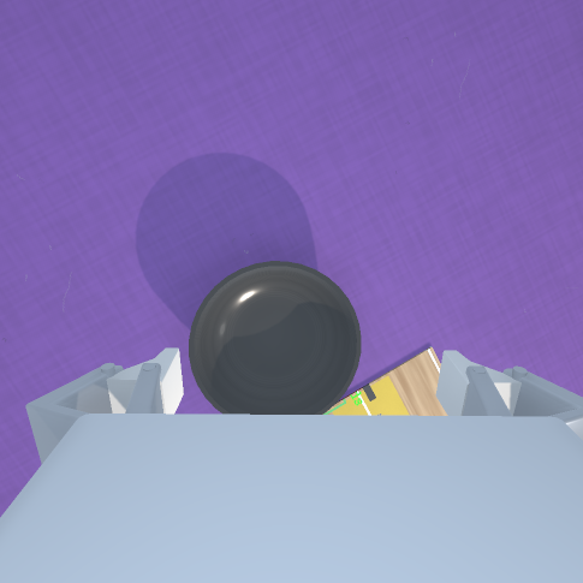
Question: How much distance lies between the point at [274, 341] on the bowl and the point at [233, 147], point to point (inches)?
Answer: 5.1 in

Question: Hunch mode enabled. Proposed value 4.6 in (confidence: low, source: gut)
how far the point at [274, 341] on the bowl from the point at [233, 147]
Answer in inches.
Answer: 5.1 in

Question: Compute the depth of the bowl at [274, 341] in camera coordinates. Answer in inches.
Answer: 9.7 in

